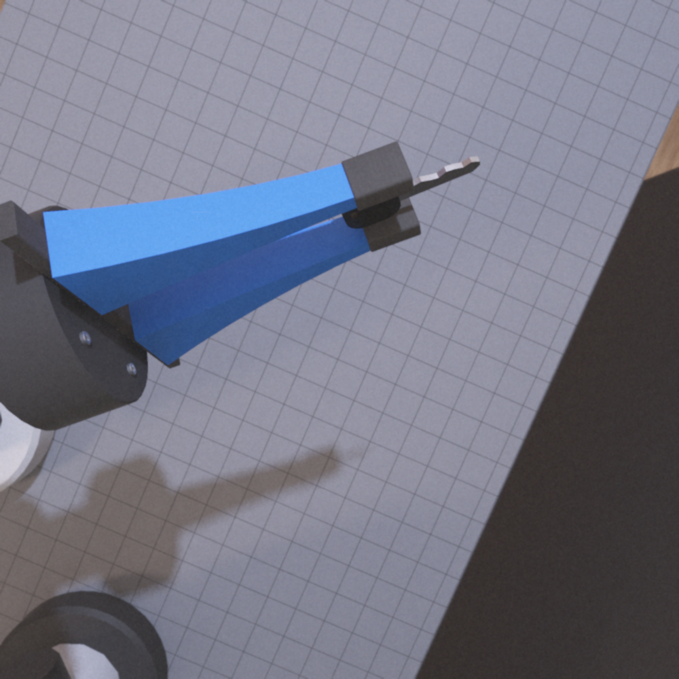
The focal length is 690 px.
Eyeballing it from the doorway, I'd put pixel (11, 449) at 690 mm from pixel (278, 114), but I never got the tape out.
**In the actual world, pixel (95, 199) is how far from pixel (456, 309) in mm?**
About 292 mm apart.

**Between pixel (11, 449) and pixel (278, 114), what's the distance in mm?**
321 mm

